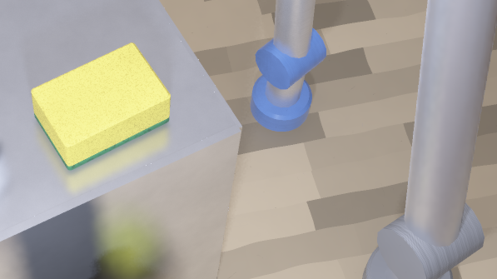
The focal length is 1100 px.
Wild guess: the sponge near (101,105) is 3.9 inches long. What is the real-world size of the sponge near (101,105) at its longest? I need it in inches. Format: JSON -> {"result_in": 4}
